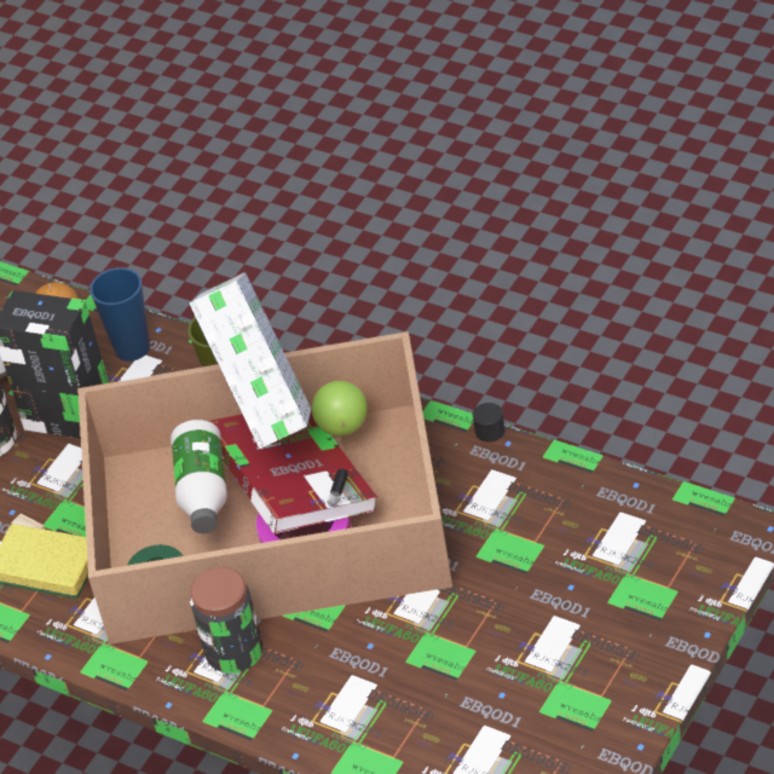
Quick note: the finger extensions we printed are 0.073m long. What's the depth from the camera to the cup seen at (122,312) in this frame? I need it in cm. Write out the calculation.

Physical size ≈ 5.6 cm
Edge pixels: (102, 321), (145, 307)
Size in pixels = sqrt((145 - 102)^2 + (321 - 307)^2) = 45 px
Focal length ≈ 2800 px
Distance = focal length * physical size / size in pixels = 2800 * 5.6 / 45 = 348.4 cm
